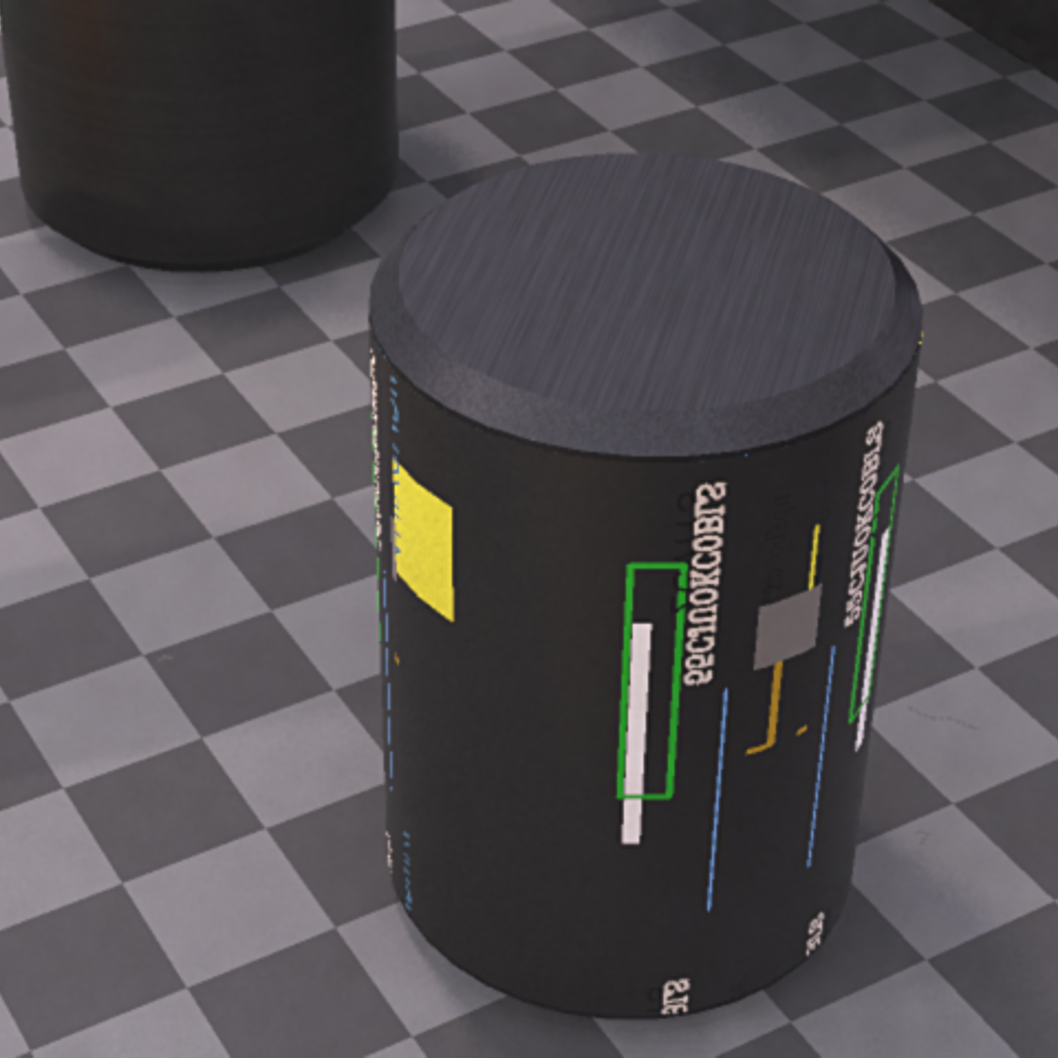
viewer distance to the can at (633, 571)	30 centimetres
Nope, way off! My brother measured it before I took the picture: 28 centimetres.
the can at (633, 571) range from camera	28 centimetres
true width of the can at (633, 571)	6 centimetres
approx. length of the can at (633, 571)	12 centimetres
